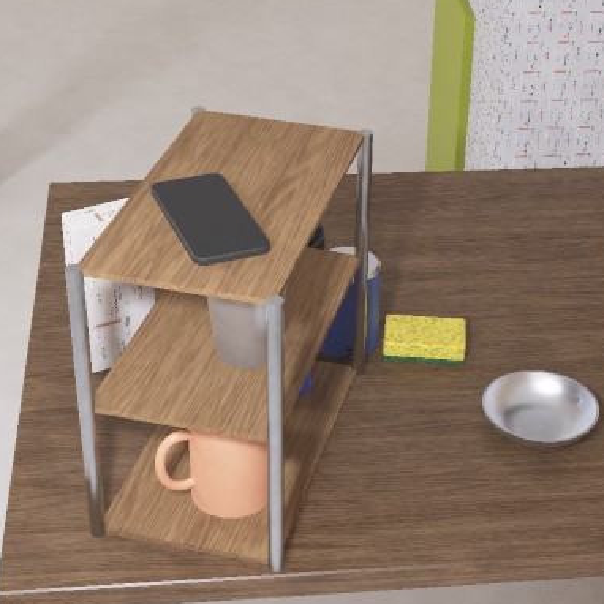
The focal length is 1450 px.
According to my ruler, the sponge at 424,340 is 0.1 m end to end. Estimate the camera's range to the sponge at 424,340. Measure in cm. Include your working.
Actual size: about 10.0 cm, as given
Endpoints: (385, 337), (464, 342)
Size in pixels = sqrt((464 - 385)^2 + (342 - 337)^2) = 79 px
Depth = focal length * actual size / size in pixels = 1450 * 10.0 / 79 = 183.5 cm
